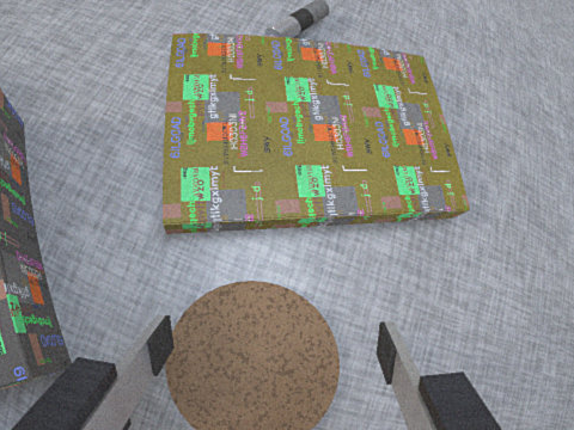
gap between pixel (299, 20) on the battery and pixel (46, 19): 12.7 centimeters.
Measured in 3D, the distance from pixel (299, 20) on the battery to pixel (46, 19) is 12.7 centimeters.
